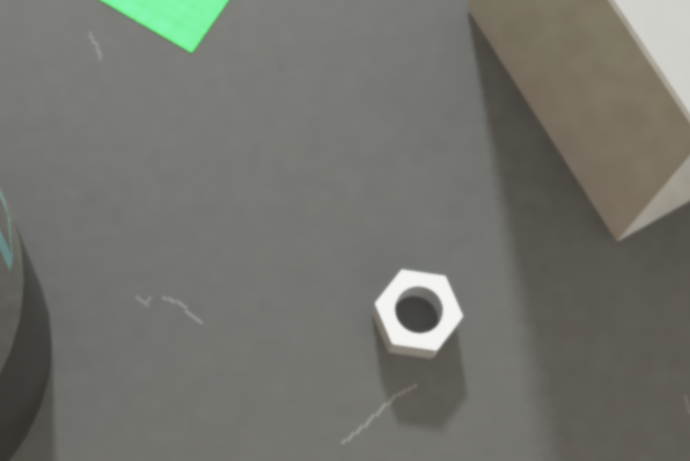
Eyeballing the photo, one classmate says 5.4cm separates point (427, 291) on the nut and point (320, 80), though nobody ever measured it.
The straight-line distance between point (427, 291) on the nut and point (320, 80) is 4.4cm.
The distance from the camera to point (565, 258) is 26.7cm.
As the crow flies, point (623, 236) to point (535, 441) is 4cm.
